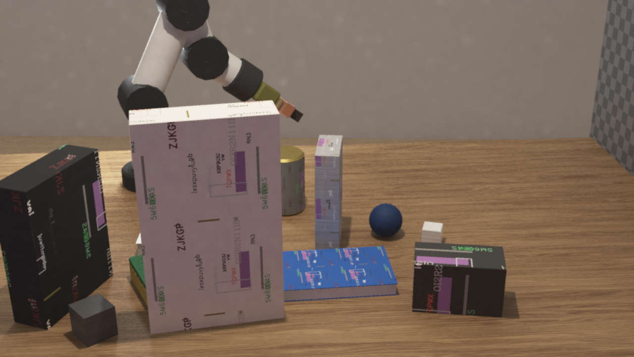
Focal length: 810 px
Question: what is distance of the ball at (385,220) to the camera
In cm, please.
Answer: 134 cm

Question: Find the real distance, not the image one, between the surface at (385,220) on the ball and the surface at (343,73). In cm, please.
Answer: 302 cm

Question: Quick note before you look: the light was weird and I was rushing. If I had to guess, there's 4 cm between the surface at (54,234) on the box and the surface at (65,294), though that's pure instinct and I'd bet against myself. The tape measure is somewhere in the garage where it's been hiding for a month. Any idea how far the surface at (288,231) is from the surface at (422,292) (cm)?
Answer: 32 cm

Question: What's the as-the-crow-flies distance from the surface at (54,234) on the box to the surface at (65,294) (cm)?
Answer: 10 cm

